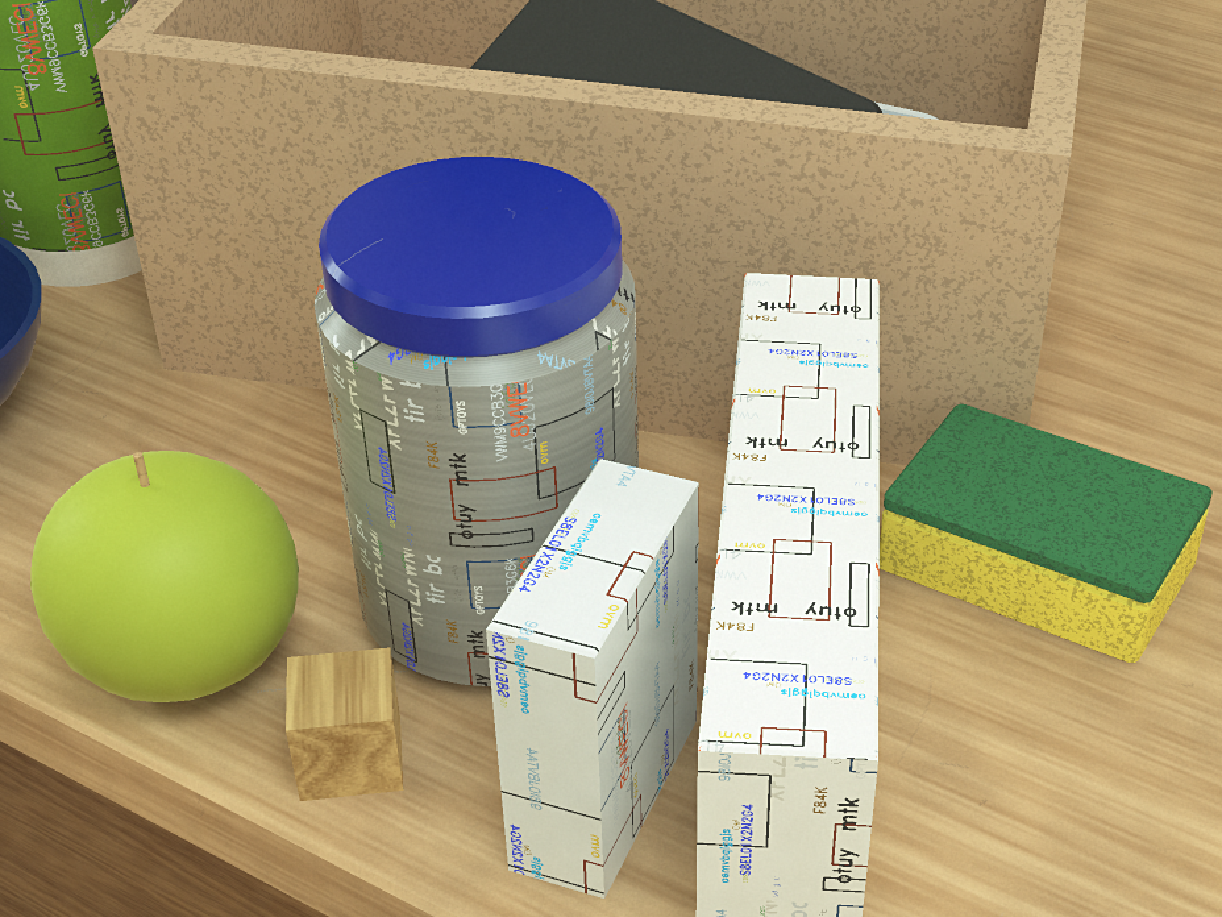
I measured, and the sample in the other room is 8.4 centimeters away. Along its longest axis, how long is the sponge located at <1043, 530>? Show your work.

Depth ~ 57.2 cm
Edges: (901, 474), (1184, 580)
Apparent size = sqrt((1184 - 901)**2 + (580 - 474)**2) = 302 px
Focal length ~ 1880 px
Actual size = depth * apparent size / focal length = 57.2 * 302 / 1880 = 9.2 cm
